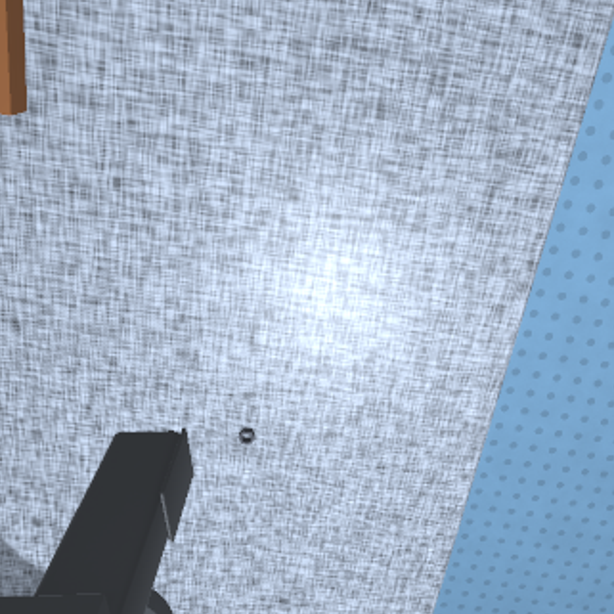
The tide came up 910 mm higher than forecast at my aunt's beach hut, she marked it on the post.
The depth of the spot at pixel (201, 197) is 379 mm.
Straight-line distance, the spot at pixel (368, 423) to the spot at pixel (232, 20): 250 mm.
